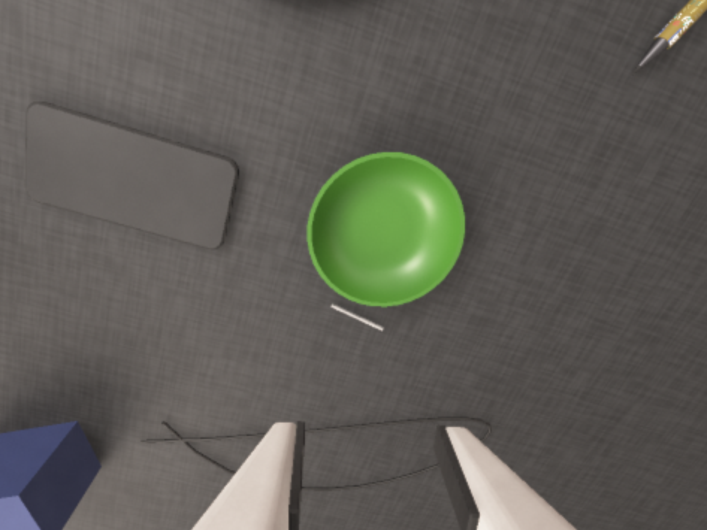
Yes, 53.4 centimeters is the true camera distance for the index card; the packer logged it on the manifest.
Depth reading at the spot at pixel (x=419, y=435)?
39.4 centimeters

